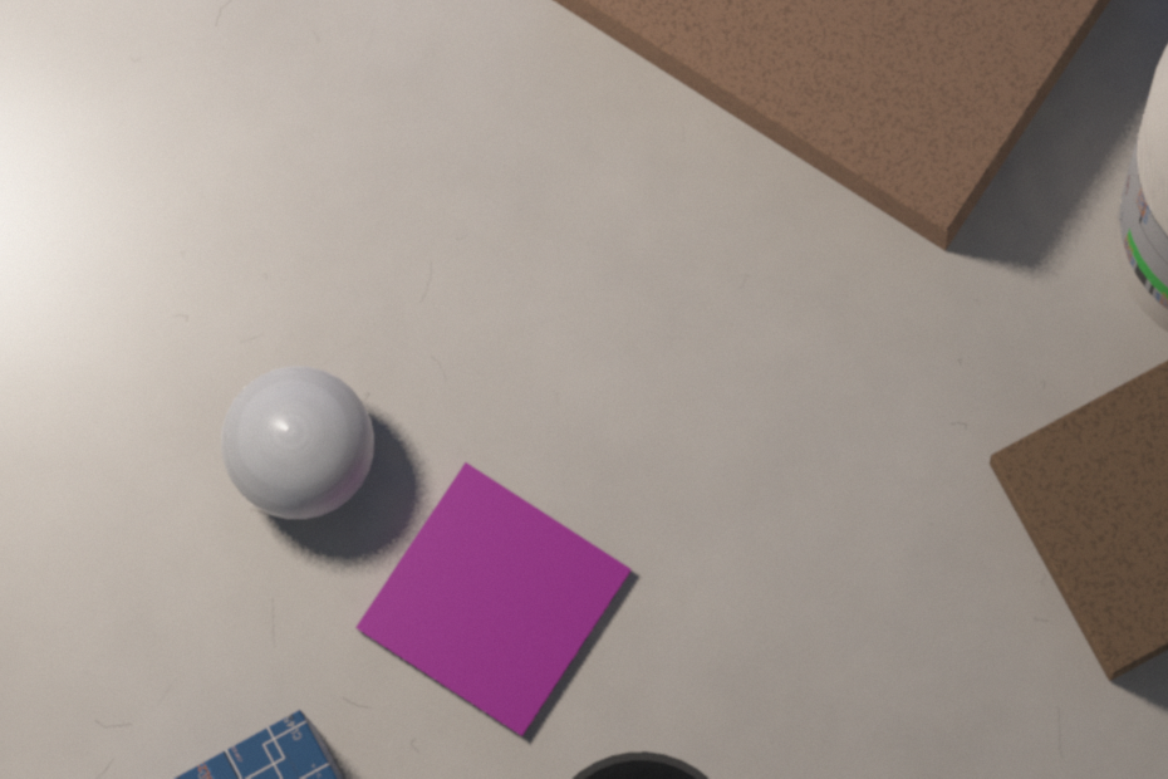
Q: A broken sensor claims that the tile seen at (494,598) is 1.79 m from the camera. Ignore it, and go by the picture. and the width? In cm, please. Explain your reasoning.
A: Depth ≈ 210.3 cm
Endpoints: (411, 544), (576, 652)
Size in pixels = sqrt((576 - 411)^2 + (652 - 544)^2) = 197 px
Focal length ≈ 5630 px
Real size = depth * size in pixels / focal length = 210.3 * 197 / 5630 = 7.4 cm
